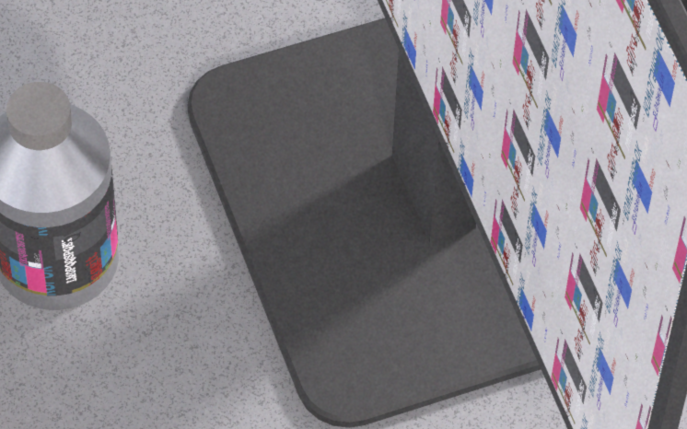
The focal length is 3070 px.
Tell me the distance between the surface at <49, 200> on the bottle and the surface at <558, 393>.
0.27 m
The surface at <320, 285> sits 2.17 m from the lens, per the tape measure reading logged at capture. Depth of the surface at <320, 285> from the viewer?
2.17 m
